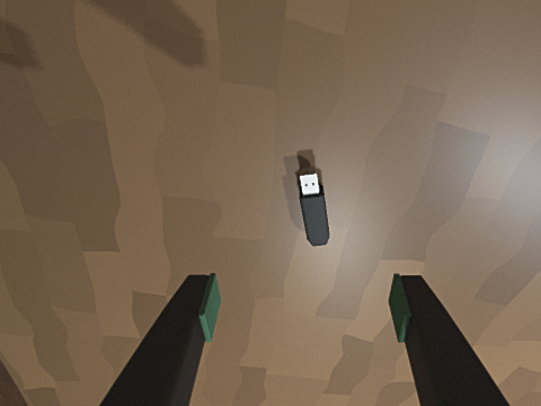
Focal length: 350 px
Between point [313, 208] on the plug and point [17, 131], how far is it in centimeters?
14.4 cm
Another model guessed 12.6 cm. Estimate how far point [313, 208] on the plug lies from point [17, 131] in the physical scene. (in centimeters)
14.4 cm
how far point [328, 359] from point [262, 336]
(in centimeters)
6 cm
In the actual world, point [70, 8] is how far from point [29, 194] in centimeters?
10.3 cm
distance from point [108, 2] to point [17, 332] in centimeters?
25.1 cm
